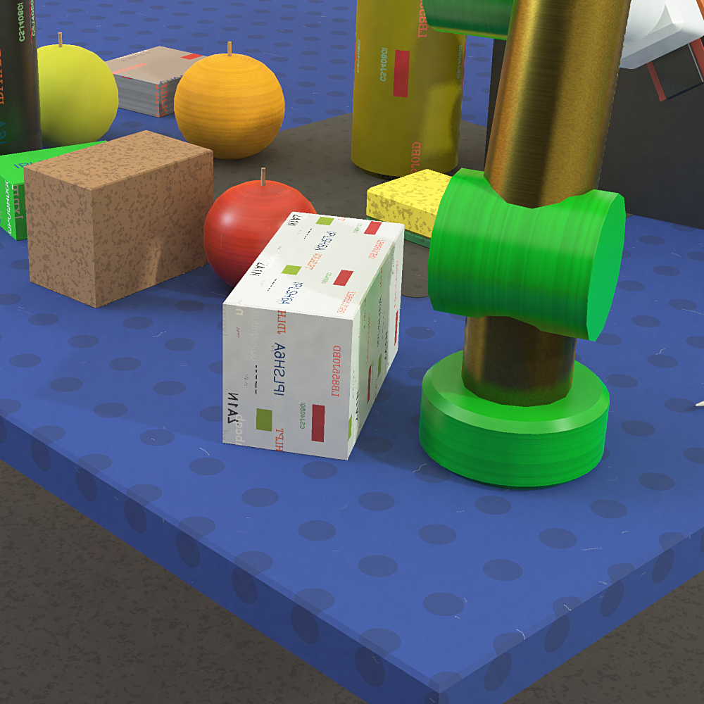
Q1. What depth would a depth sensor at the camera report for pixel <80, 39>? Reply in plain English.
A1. Pixel <80, 39> is at a depth of 1400mm.

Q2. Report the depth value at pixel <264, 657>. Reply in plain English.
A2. Measured from the camera, pixel <264, 657> is 1706mm away.

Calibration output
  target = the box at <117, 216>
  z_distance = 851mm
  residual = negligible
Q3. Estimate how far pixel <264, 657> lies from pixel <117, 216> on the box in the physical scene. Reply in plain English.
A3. From pixel <117, 216> on the box to pixel <264, 657> it is 951mm.

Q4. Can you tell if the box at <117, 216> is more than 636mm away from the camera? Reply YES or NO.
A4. YES.

